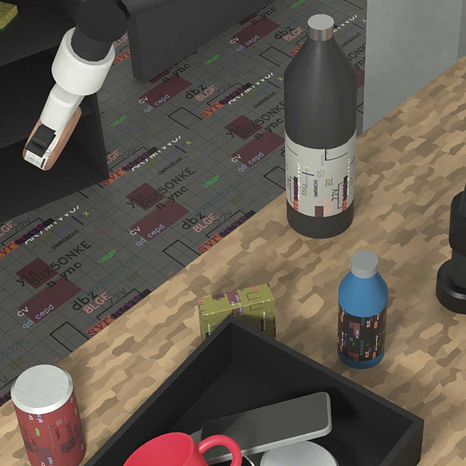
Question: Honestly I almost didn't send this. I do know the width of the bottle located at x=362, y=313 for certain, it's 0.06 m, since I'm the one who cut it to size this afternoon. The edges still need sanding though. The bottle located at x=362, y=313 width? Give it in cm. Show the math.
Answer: True size ~ 6.0 cm (your figure)
Answer: 6.0 cm
